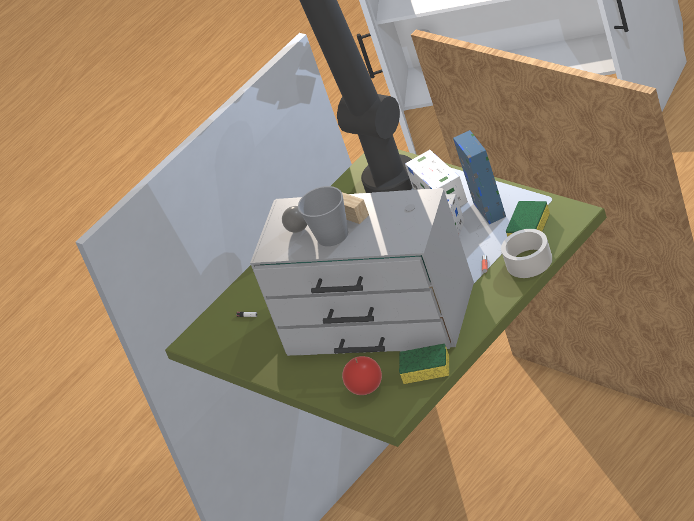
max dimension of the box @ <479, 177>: 0.2 m
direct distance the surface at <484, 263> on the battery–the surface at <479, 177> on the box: 0.18 m
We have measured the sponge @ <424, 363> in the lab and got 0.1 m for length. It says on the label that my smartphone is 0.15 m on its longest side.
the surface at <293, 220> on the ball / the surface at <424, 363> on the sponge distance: 0.38 m
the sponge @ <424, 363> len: 0.1 m
